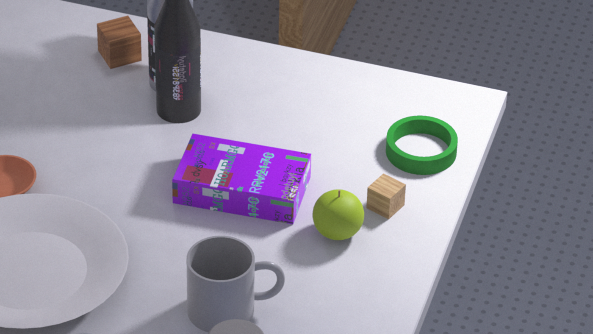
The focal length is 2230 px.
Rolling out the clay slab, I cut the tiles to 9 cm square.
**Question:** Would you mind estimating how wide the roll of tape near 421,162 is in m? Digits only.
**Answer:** 0.09

